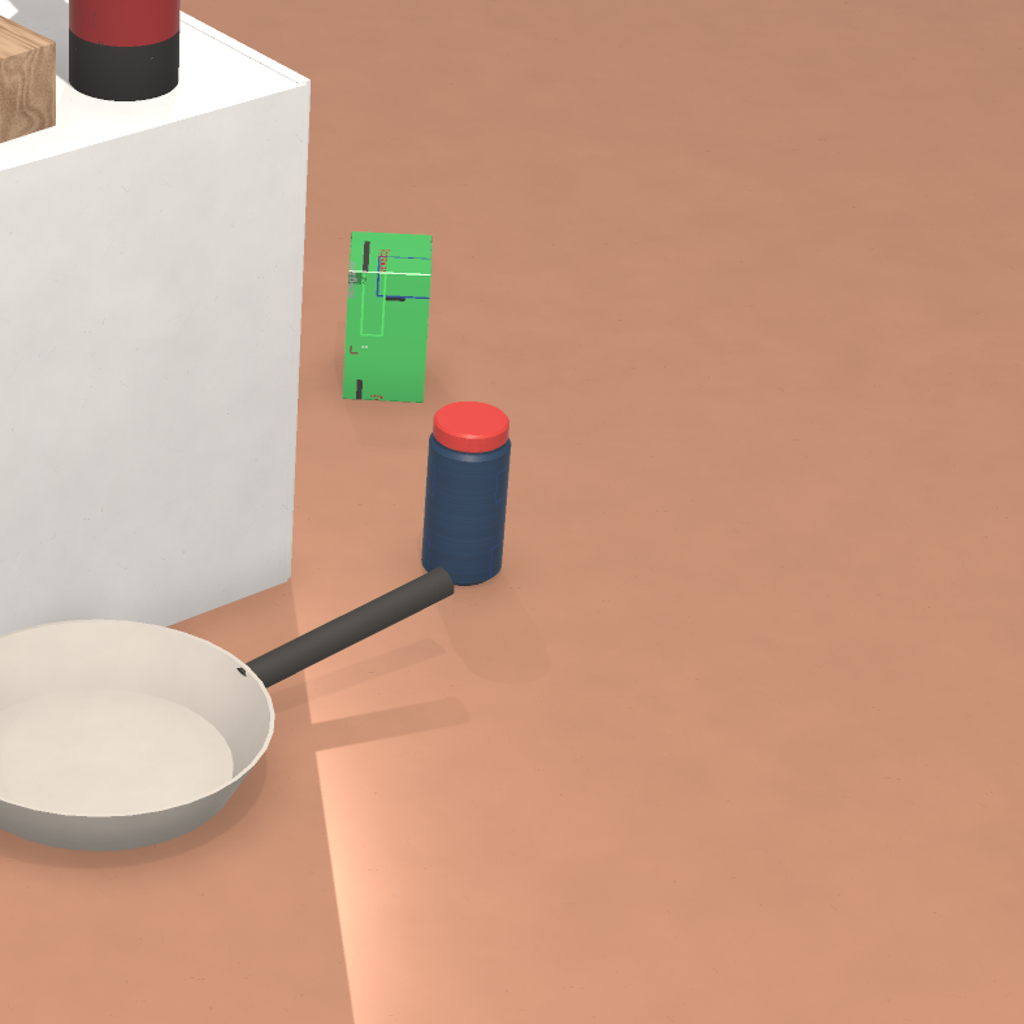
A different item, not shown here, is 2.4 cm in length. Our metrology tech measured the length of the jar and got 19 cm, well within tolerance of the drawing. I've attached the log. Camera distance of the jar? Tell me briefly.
The camera depth at the jar is 338 cm.
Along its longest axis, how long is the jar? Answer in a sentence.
The true length of the jar, not its pixel size, is 19 cm.
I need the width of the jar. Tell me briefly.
Width-wise, the jar comes in at 8 cm.
